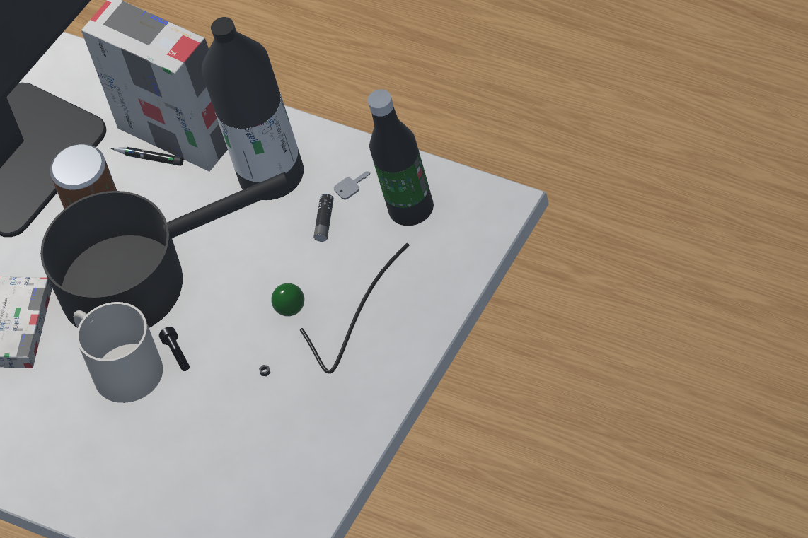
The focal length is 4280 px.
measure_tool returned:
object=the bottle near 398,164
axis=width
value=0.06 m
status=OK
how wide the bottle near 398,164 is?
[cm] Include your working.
Actual size = 6.0 cm (given)
There's nothing to calculate: the width is 6.0 cm.
